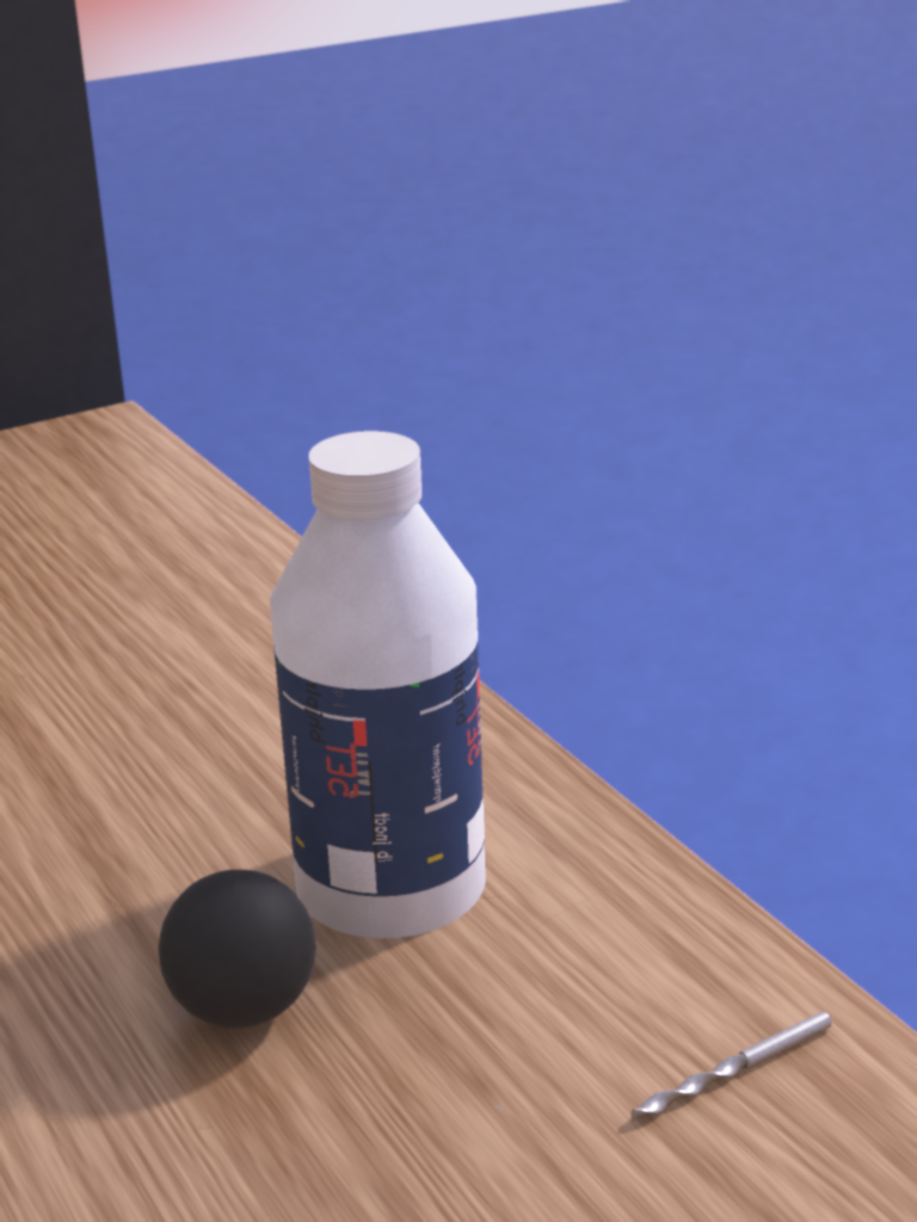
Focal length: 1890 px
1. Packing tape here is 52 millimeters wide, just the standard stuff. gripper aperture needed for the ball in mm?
42 millimeters
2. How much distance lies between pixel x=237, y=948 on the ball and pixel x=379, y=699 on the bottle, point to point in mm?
76 millimeters
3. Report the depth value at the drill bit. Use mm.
494 millimeters
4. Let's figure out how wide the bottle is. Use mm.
56 millimeters
